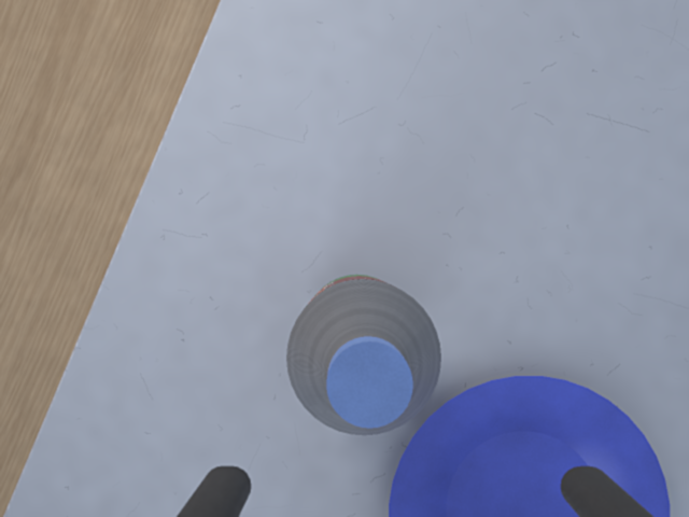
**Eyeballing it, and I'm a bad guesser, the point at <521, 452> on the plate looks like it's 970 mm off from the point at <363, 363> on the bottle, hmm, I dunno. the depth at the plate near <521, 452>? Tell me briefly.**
Somewhere near 365 mm.

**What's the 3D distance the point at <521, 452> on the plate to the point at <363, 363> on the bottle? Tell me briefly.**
Somewhere around 226 mm.

